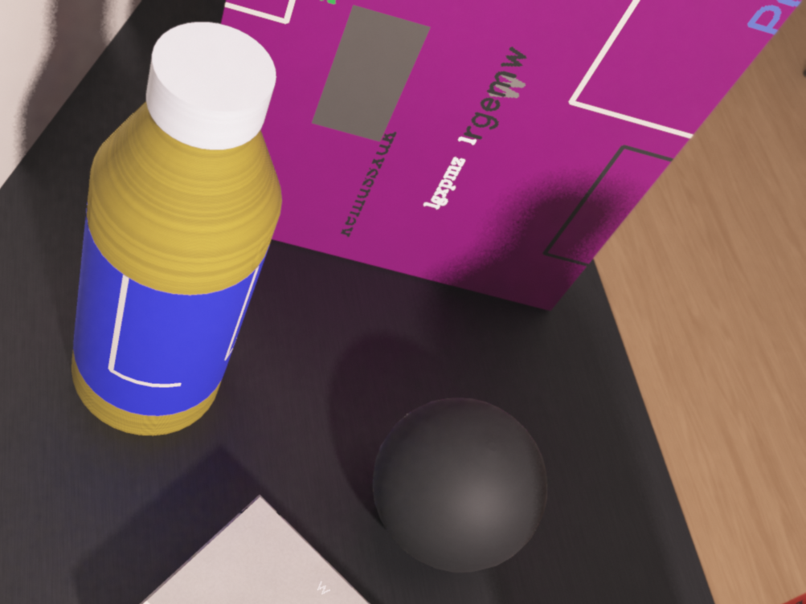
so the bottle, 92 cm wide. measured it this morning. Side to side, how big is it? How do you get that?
92 cm can't be right, so I'll go by the picture.
Depth: about 27.3 cm
Edges: (85, 219), (270, 239)
Size in pixels = sqrt((270 - 85)^2 + (239 - 219)^2) = 186 px
Focal length: about 1000 px
Physical size = depth * size in pixels / focal length = 27.3 * 186 / 1000 = 5.1 cm
